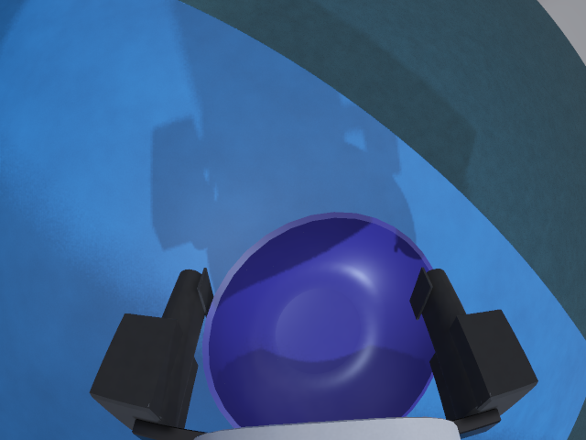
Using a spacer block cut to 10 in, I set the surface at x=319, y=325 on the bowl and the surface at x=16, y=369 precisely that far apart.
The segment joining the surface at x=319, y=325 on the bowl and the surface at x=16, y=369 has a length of 10 in.
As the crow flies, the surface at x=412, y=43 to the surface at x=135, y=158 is 69 in.
